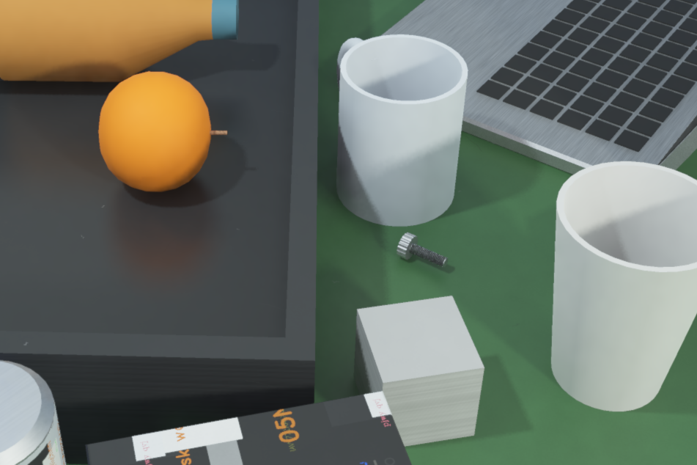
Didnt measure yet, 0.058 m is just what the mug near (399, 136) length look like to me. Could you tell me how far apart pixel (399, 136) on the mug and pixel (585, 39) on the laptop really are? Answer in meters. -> 0.239 m.
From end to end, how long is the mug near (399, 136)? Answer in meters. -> 0.111 m.
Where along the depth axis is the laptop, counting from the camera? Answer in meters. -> 0.816 m.
